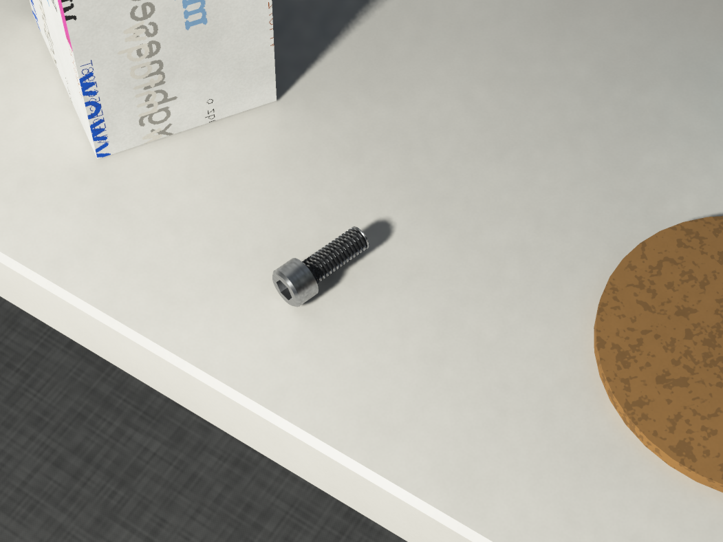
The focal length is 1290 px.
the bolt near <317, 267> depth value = 36.6 centimetres
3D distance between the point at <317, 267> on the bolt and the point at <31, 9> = 14.9 centimetres
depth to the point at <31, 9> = 43.5 centimetres
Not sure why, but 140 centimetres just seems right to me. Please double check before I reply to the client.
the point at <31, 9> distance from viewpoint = 43.5 centimetres
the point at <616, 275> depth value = 37.3 centimetres
